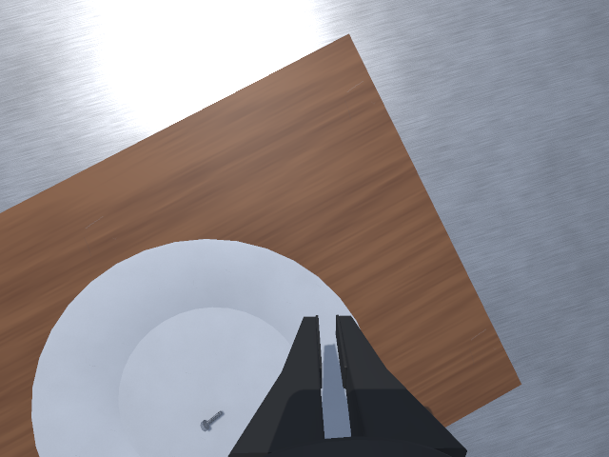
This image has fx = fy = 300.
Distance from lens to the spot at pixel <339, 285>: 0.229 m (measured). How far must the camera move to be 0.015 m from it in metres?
0.214 m
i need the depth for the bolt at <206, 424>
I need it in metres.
0.219 m
